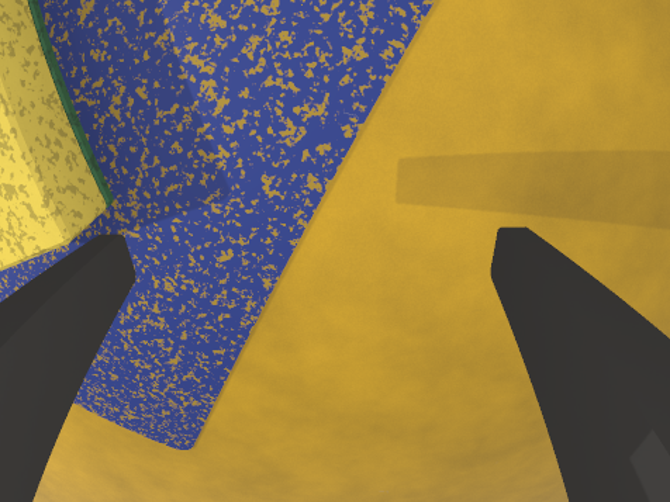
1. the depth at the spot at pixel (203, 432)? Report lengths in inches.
9.5
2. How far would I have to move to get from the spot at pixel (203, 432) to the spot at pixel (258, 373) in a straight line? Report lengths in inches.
3.1
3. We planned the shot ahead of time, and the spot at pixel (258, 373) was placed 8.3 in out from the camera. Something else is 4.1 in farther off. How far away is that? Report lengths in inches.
12.4
